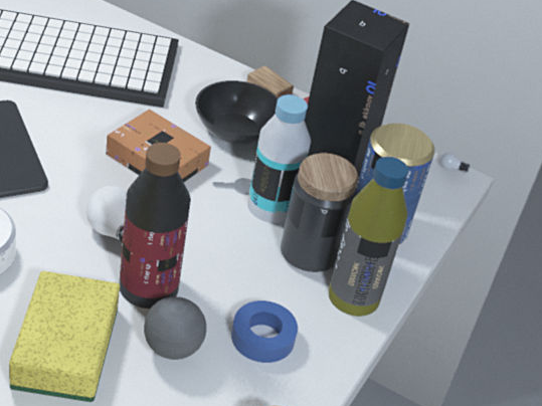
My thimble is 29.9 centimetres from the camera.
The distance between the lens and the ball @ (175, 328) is 94.9 centimetres.
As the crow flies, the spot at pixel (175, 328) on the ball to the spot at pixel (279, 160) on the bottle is 22.5 centimetres.
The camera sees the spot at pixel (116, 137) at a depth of 116.4 centimetres.
